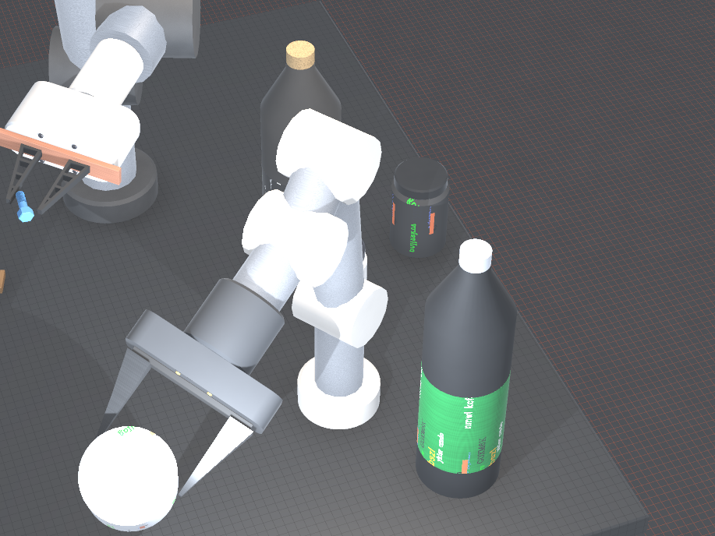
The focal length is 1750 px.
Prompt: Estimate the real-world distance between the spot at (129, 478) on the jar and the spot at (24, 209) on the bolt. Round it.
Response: 26 centimetres

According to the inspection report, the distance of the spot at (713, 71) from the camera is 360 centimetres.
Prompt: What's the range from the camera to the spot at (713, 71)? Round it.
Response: 360 centimetres

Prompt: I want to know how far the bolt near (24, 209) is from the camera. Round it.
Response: 154 centimetres

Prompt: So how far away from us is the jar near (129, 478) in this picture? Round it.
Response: 148 centimetres

